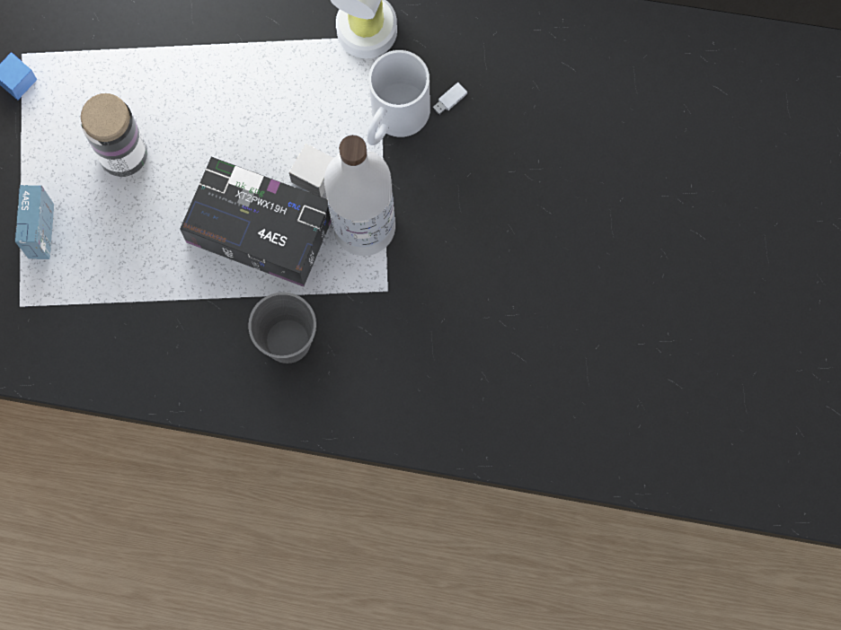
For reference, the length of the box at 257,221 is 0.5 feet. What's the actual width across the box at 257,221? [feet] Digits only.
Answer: 0.3
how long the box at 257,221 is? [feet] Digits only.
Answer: 0.5
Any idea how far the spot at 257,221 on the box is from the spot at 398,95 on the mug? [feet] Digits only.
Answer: 0.8
